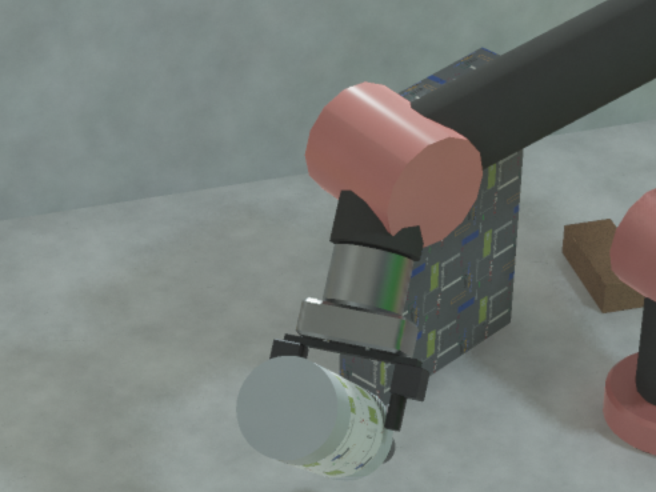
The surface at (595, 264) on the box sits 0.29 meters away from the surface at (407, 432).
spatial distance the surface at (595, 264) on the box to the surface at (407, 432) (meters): 0.29
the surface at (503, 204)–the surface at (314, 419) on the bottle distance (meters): 0.52
